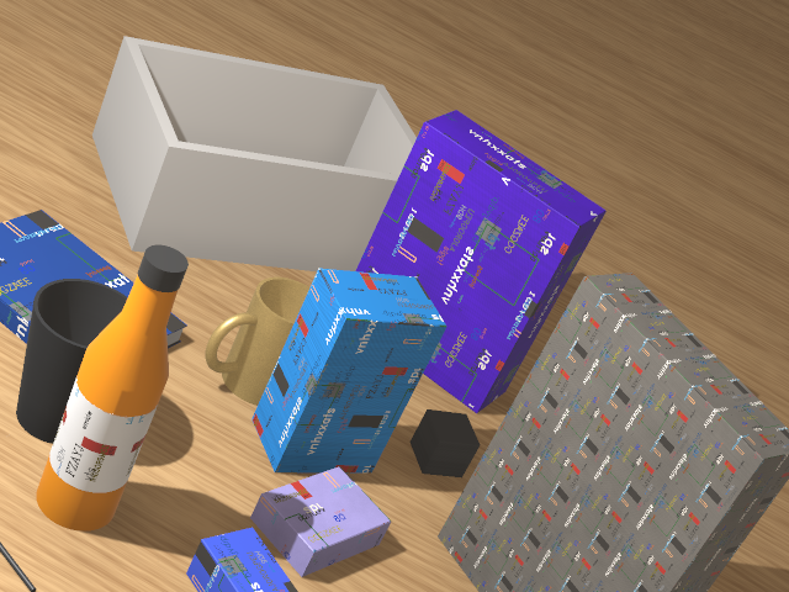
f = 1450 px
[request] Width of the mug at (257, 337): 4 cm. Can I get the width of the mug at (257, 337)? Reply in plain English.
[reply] 4 cm
